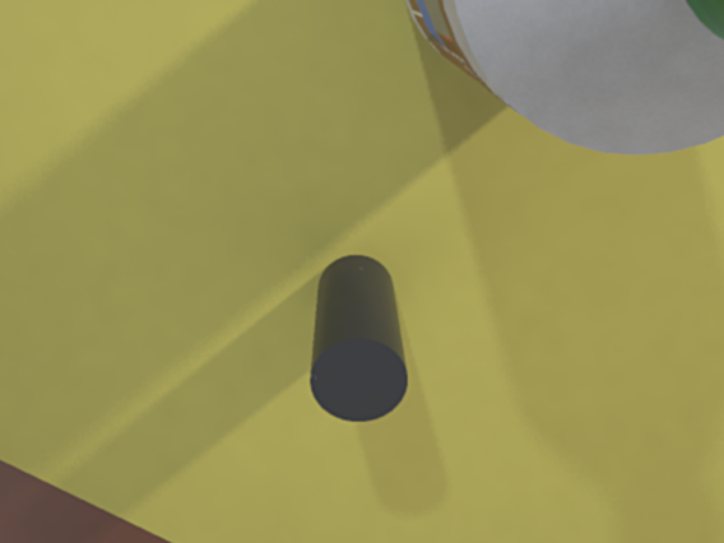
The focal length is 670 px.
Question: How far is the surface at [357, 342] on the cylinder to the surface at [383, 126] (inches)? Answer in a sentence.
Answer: The Euclidean distance from the surface at [357, 342] on the cylinder to the surface at [383, 126] measures 3 in.

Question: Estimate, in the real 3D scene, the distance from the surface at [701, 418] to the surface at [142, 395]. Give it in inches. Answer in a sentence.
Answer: A string stretched from the surface at [701, 418] to the surface at [142, 395] would measure 8.7 in.

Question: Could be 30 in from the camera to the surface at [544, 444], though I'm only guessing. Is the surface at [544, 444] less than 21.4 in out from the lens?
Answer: yes

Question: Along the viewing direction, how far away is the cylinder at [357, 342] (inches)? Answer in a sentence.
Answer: The z-distance from the camera to the cylinder at [357, 342] is 7.1 in.

